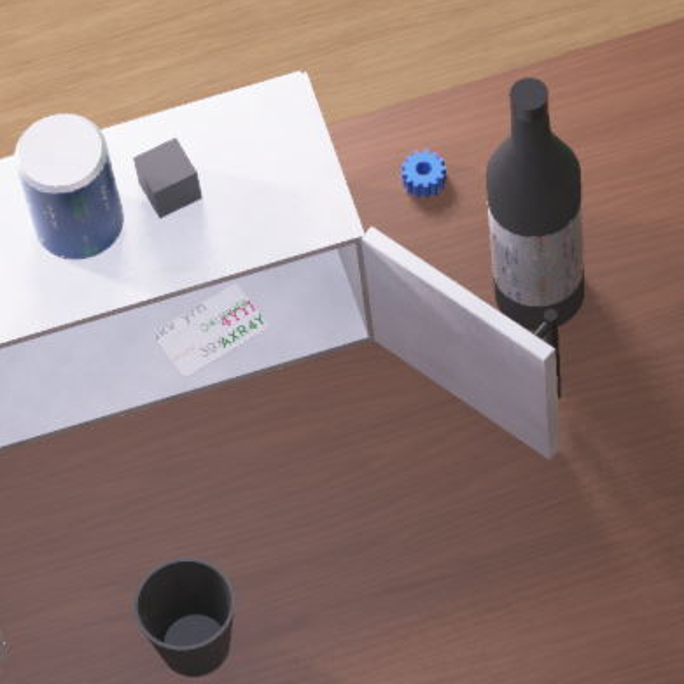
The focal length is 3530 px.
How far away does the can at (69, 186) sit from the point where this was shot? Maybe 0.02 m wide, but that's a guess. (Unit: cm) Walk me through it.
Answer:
True size ≈ 7.0 cm
Endpoints: (27, 199), (112, 174)
Apparent size = √((112 − 27)² + (199 − 174)²) = 89 px
Depth = focal length × true size ÷ apparent size = 3530 × 7.0 ÷ 89 = 277.6 cm
